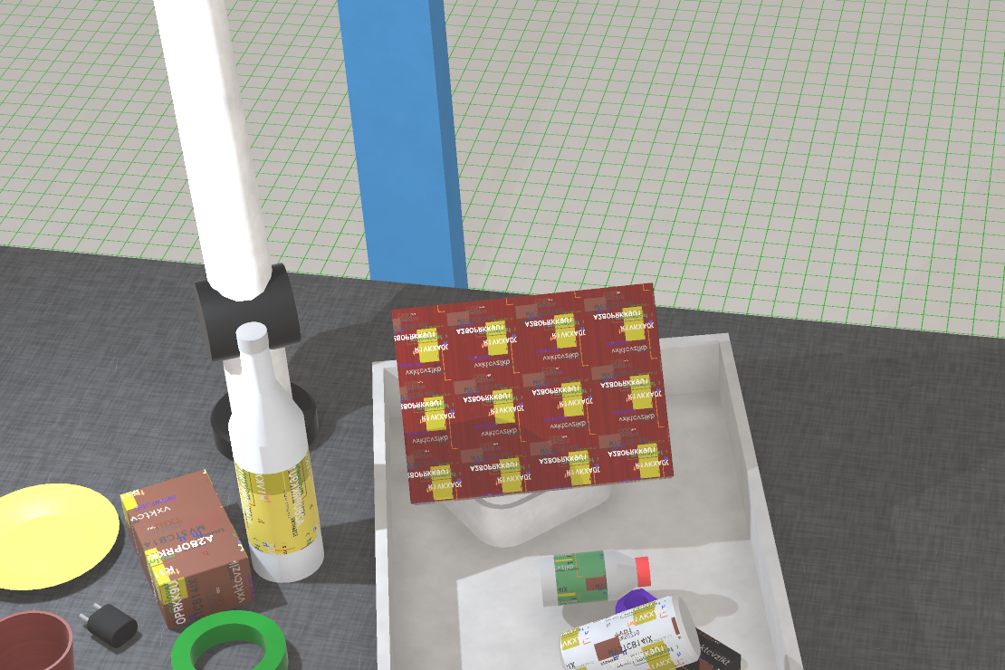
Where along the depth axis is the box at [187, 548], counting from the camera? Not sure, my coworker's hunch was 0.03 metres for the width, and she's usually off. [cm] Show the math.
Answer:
Real span ≈ 10.0 cm
Edges: (140, 563), (235, 531)
Span in pixels = √((235 − 140)² + (563 − 531)²) = 100 px
Focal length ≈ 2250 px
Distance = focal length × real span ÷ span in pixels = 2250 × 10.0 ÷ 100 = 225.0 cm
